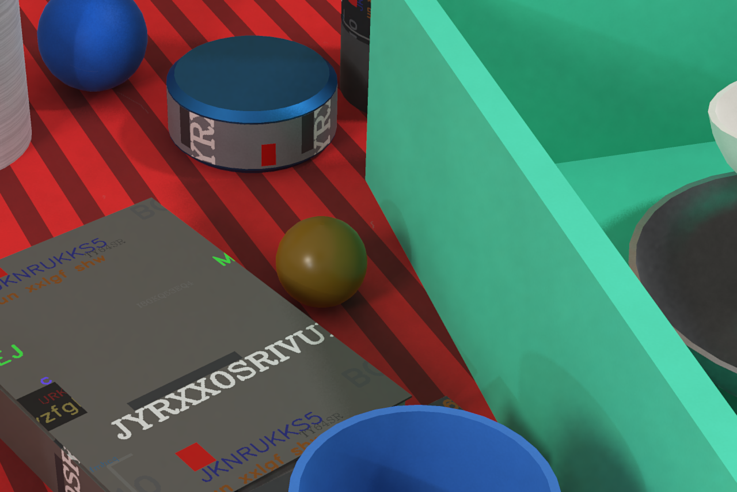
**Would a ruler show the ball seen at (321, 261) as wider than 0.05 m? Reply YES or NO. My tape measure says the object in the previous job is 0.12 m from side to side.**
NO.

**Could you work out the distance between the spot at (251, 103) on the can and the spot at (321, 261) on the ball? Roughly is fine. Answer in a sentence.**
The distance from the spot at (251, 103) on the can to the spot at (321, 261) on the ball is 0.13 m.

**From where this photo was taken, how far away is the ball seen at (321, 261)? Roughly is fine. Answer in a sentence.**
Along the camera's viewing axis, the ball seen at (321, 261) is 0.71 m out.

